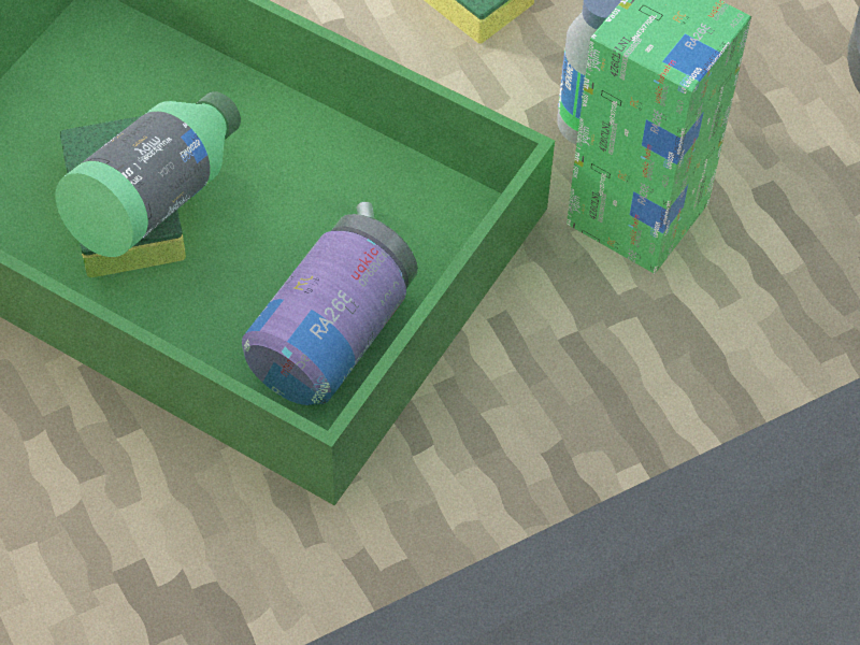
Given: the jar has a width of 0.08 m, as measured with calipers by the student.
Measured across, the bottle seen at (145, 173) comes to 0.07 m.
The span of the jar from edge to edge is 0.08 m.
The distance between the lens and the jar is 1.52 m.
